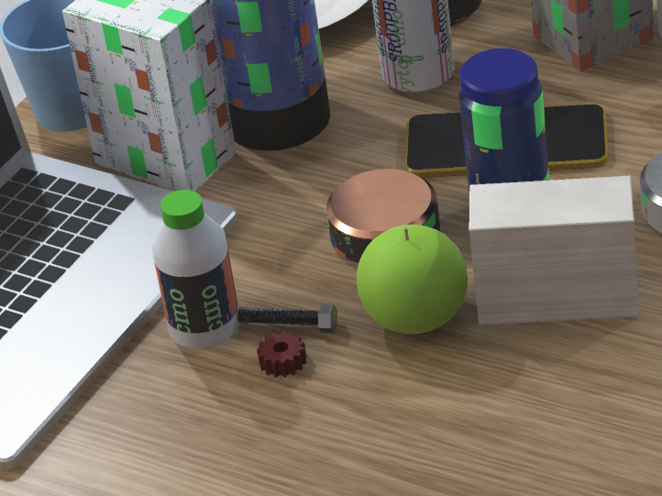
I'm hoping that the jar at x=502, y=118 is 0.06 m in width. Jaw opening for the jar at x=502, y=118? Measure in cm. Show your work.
Distance from the camera ≈ 178.2 cm
Edge pixels: (462, 123), (543, 115)
Apparent span = √((543 - 462)² + (123 - 115)²) = 81 px
Focal length ≈ 2420 px
Real span = distance from the camera · apparent span / focal length = 178.2 · 81 / 2420 = 6.0 cm
